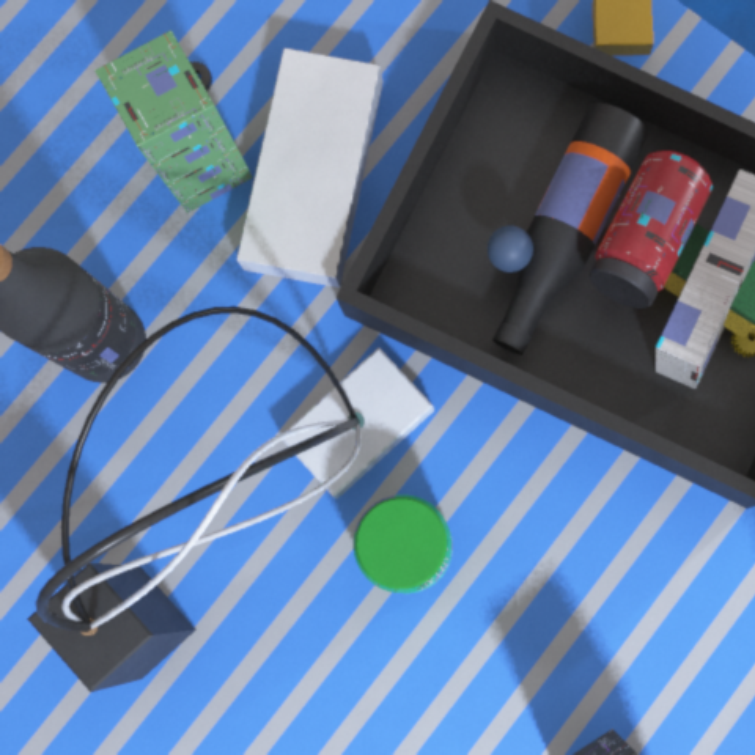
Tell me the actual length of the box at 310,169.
Approx. 20.5 cm.
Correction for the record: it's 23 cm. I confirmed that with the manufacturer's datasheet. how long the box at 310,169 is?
23 cm.
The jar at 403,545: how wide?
Approx. 8.8 cm.
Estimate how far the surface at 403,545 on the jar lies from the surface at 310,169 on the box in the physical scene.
Approx. 39.5 cm.
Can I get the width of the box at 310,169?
Approx. 10.4 cm.
